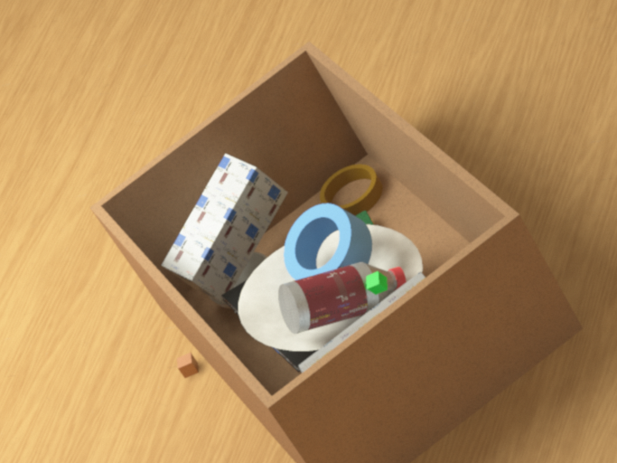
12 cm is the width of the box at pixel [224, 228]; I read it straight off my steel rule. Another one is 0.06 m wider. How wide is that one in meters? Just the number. 0.18
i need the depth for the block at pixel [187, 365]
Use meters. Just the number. 4.03
